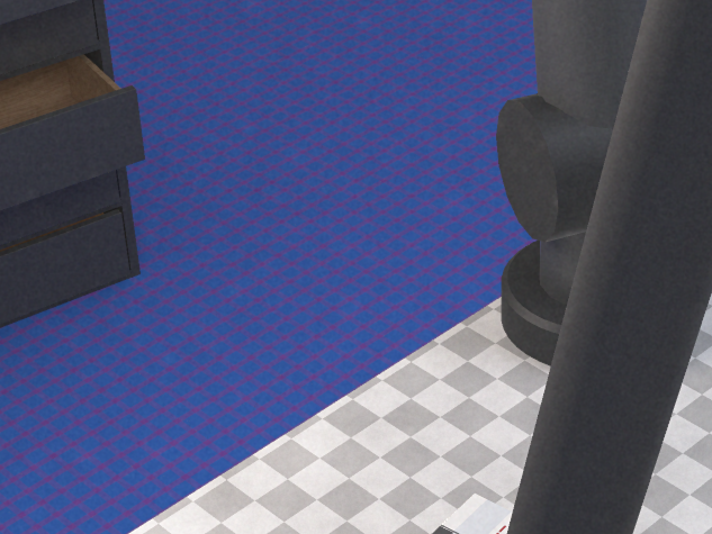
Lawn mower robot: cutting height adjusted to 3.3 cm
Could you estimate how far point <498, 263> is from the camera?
Looks like 268.9 cm.
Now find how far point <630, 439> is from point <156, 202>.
217 cm
